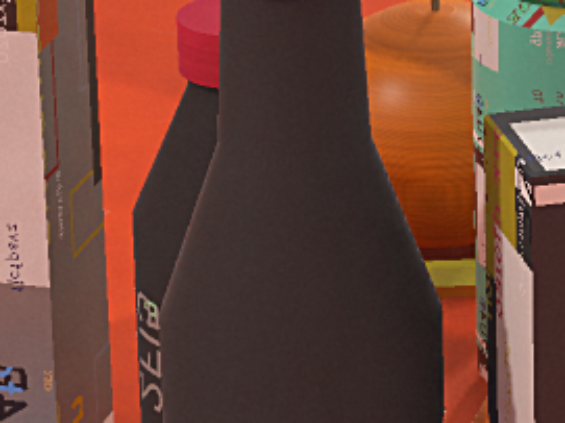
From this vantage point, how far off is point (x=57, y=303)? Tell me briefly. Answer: Somewhere near 120.3 cm.
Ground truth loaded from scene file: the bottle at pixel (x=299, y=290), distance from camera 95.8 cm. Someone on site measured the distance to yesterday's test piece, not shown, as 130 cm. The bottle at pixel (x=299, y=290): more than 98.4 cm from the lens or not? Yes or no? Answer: No.
